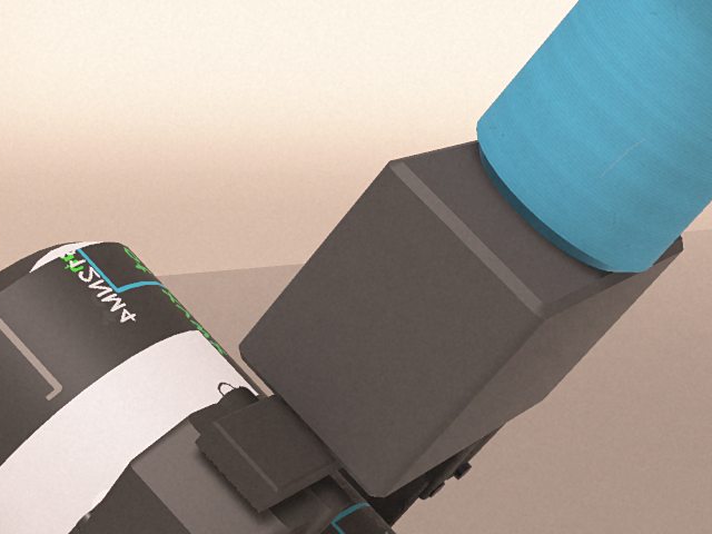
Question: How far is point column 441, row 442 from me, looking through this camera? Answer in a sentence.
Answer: The camera is separated from point column 441, row 442 by 31.5 centimetres.

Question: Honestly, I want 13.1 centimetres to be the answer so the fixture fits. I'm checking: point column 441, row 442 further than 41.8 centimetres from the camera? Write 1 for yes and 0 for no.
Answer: 0

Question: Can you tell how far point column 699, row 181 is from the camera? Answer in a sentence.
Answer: Point column 699, row 181 sits 31.1 centimetres from the camera.

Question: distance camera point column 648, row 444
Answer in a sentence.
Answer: The z-distance from the camera to point column 648, row 444 is 335.6 centimetres.

